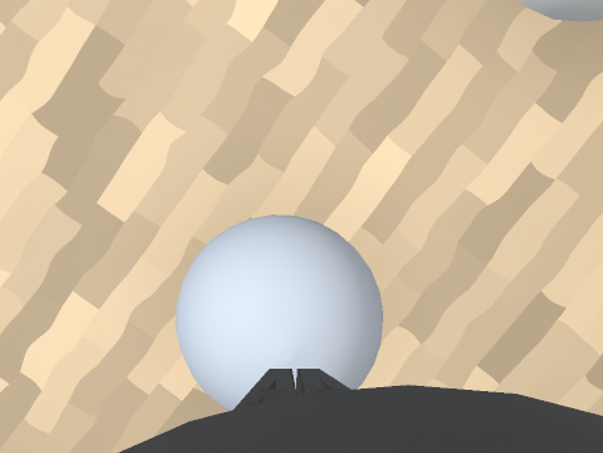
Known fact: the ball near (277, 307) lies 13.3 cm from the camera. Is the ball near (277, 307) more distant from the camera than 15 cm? no
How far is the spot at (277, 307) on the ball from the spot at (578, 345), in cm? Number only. 11.4
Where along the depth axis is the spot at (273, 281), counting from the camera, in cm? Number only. 13.5
